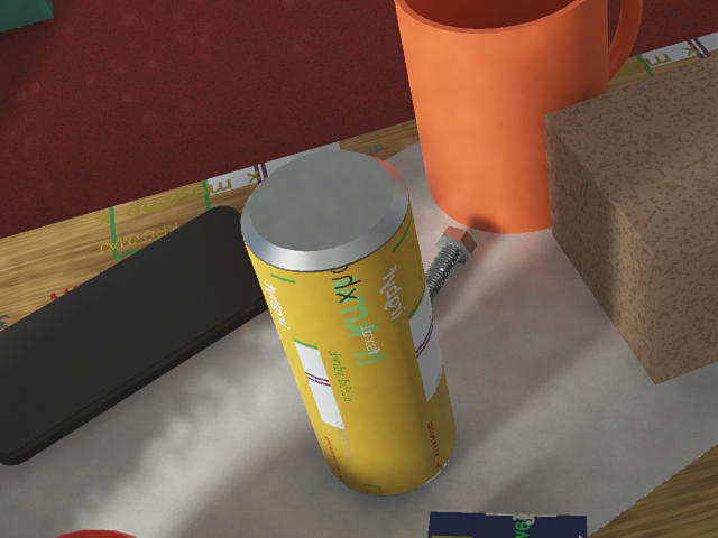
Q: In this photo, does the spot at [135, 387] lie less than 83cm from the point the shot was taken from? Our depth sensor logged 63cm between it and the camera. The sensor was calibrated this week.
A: yes
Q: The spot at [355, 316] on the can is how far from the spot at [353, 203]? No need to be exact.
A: It comes to 5cm.
